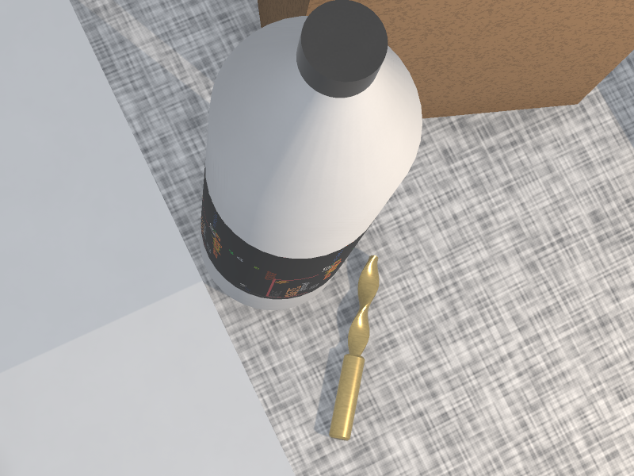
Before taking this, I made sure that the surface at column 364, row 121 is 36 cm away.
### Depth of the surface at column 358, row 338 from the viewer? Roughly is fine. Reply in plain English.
That's 58 cm.

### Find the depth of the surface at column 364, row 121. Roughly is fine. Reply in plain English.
According to the information above, 36 cm.

